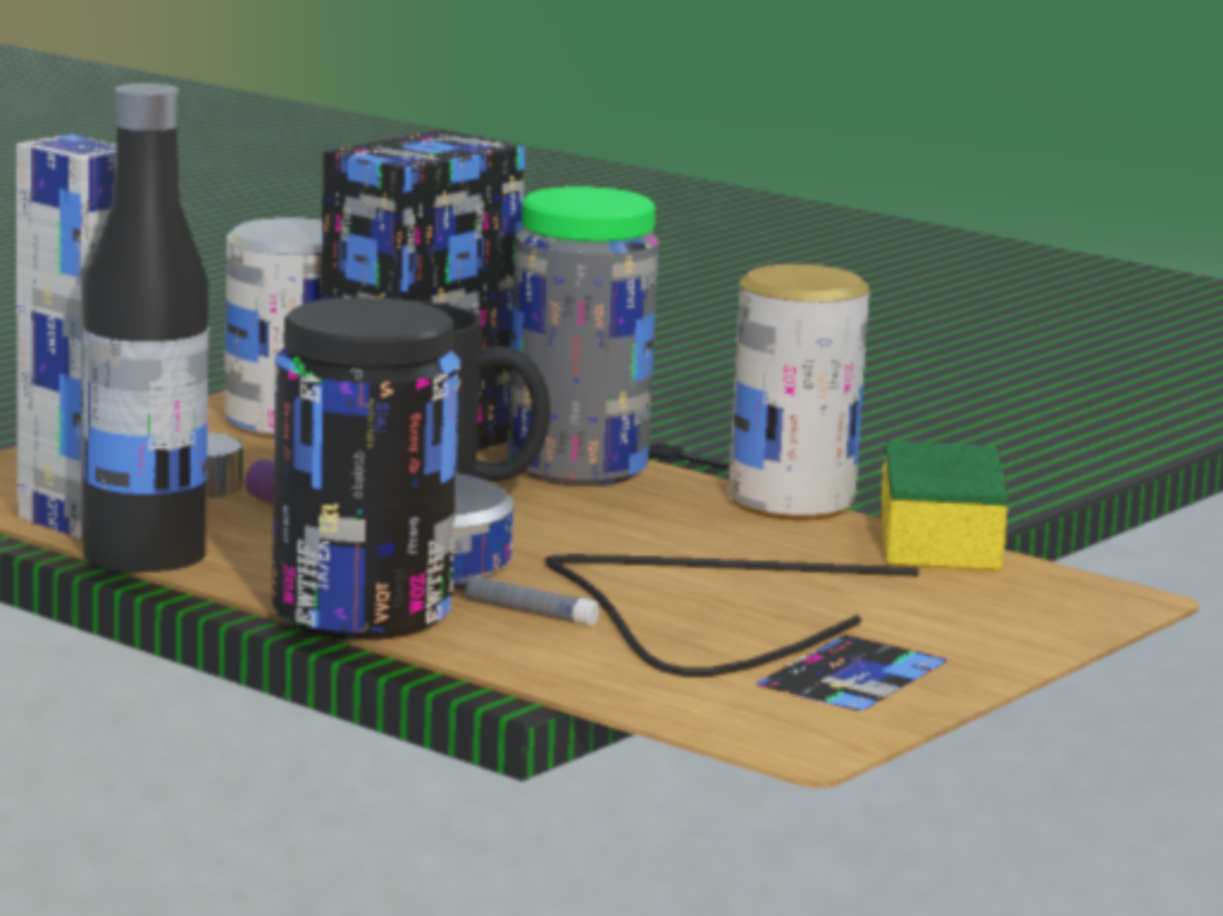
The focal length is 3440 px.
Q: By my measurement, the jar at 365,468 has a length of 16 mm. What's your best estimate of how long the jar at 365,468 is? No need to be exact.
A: I think there's been a mix-up: it looks like 16 cm, not 16 mm.
